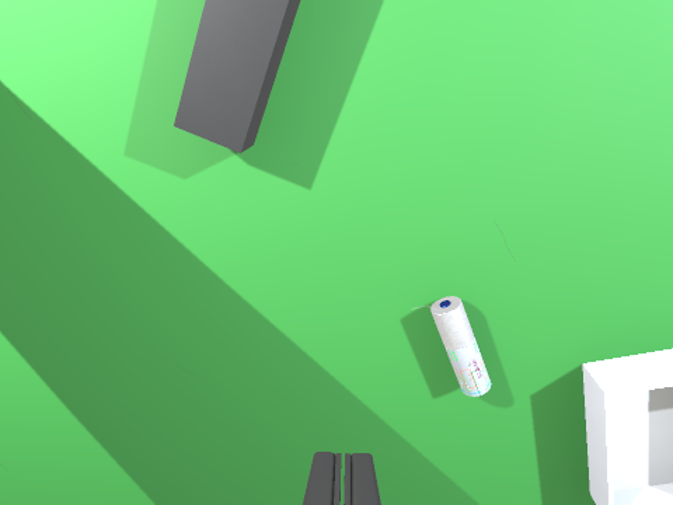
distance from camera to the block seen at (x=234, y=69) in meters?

0.229

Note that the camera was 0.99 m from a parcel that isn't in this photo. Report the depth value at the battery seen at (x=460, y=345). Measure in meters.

0.294

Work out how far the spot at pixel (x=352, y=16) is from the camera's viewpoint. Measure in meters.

0.245

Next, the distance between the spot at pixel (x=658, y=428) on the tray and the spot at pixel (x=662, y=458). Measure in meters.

0.03

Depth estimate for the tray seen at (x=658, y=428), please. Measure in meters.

0.332

